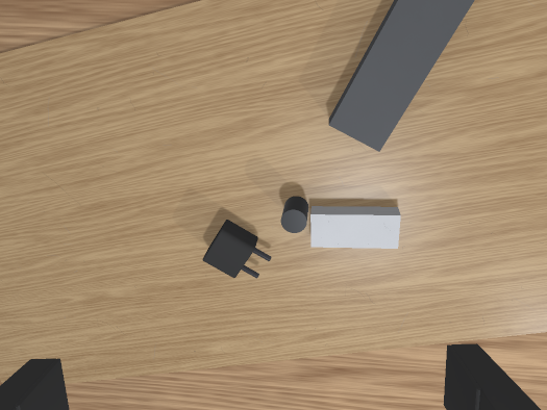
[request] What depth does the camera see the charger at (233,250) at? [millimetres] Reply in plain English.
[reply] Measured from the camera, the charger at (233,250) is 324 millimetres away.
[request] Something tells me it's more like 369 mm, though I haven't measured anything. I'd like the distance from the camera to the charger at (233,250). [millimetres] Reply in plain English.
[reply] The camera sees the charger at (233,250) at a depth of 324 millimetres.
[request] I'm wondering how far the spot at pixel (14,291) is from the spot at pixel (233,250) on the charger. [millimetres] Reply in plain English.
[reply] The segment joining the spot at pixel (233,250) on the charger and the spot at pixel (14,291) has a length of 220 millimetres.
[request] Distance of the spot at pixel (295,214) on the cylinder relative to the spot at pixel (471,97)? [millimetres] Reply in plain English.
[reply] Going straight from the spot at pixel (295,214) on the cylinder to the spot at pixel (471,97) covers 140 millimetres.
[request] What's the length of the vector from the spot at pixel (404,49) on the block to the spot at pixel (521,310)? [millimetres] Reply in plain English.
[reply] The distance from the spot at pixel (404,49) on the block to the spot at pixel (521,310) is 231 millimetres.
